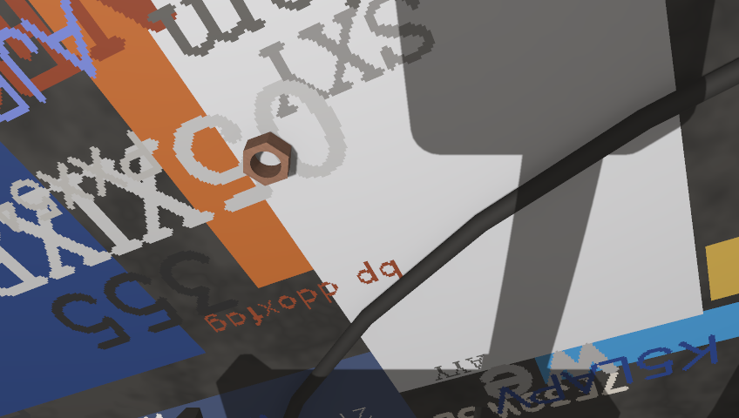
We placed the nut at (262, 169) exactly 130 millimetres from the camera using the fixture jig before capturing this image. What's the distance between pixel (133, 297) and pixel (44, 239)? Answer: 29 millimetres
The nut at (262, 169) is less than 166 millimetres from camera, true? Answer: yes
